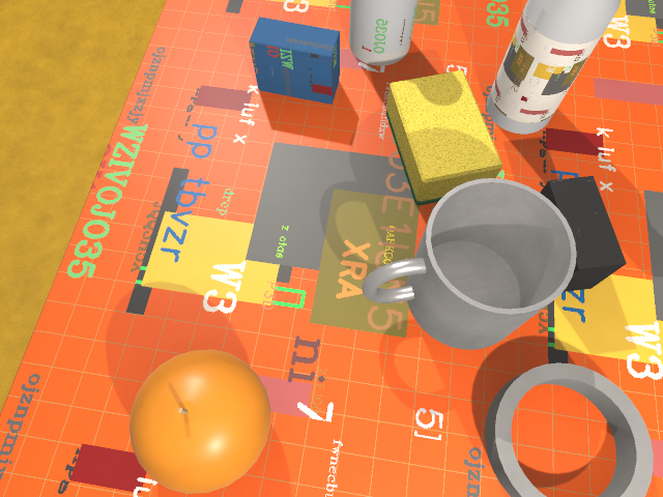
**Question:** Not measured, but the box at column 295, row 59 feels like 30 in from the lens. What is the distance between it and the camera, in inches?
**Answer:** 16 in

